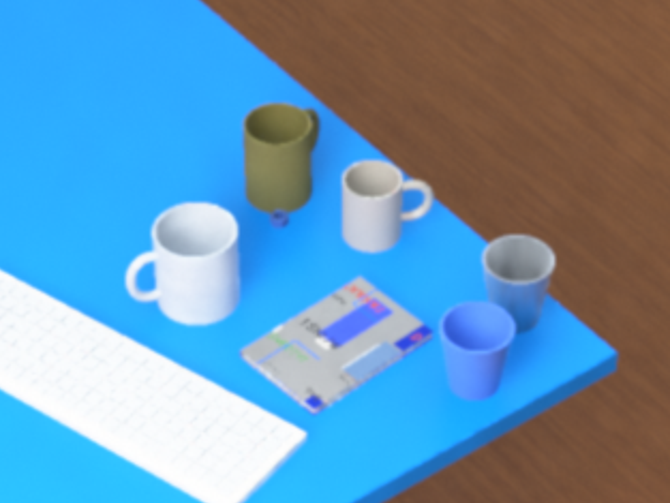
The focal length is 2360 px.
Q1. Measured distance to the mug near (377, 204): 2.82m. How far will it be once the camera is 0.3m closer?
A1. 2.52m

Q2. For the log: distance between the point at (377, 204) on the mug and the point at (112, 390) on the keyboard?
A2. ~0.4m

